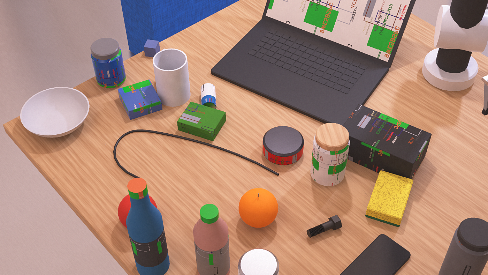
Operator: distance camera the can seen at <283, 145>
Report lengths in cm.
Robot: Approx. 134.5 centimetres
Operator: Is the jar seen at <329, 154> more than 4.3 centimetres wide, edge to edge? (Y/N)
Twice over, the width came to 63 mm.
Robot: Y
